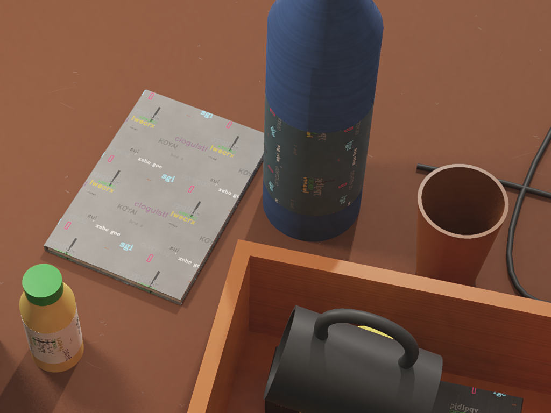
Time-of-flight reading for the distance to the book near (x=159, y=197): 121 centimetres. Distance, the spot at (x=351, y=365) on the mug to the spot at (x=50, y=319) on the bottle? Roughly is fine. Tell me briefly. Straight line: 25 centimetres.
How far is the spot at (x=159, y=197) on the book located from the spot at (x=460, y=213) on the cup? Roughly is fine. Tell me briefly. Straight line: 26 centimetres.
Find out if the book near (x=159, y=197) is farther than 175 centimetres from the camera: no
